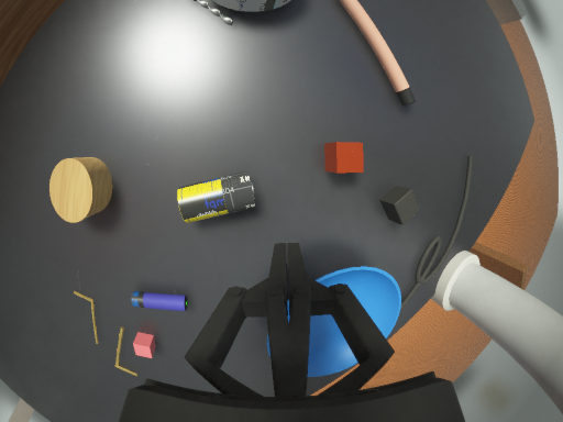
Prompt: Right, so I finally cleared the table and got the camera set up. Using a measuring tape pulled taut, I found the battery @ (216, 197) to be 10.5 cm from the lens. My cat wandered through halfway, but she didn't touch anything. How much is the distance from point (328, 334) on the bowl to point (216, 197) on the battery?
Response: Roughly 13.8 cm.

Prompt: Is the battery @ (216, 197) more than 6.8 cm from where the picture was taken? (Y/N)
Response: Y.

